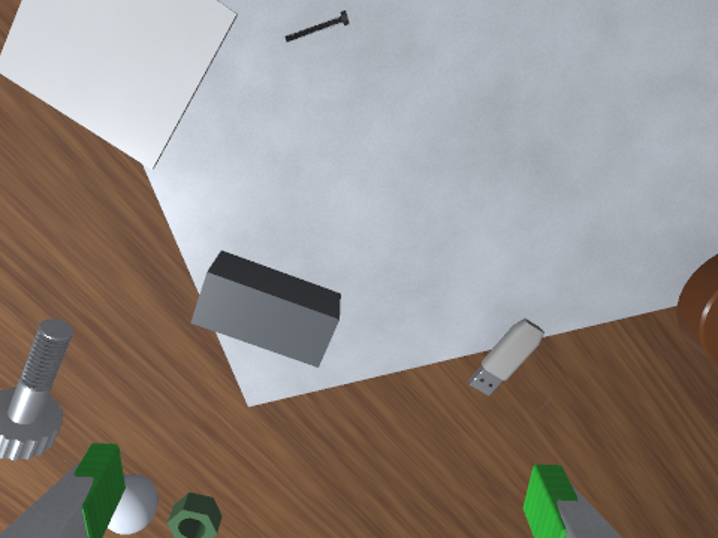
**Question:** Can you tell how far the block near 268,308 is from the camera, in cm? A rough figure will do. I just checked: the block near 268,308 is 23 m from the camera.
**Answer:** Roughly 23 centimeters. The 23 m figure must have the wrong number or unit.

